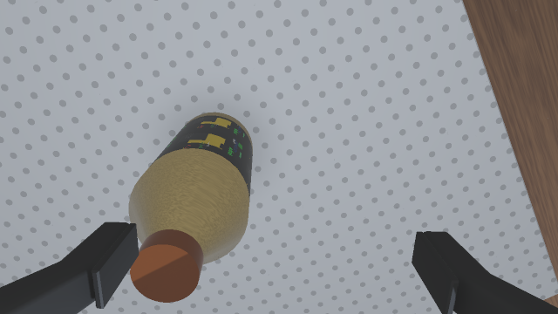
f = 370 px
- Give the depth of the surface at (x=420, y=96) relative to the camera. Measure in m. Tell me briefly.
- Close to 0.336 m.
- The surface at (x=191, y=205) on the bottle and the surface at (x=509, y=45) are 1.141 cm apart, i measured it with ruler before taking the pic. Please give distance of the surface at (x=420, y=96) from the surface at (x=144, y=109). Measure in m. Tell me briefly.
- Somewhere around 0.25 m.
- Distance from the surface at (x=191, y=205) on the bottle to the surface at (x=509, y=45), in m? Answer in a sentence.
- Roughly 1.141 m. The 1.141 cm figure must have the wrong number or unit.
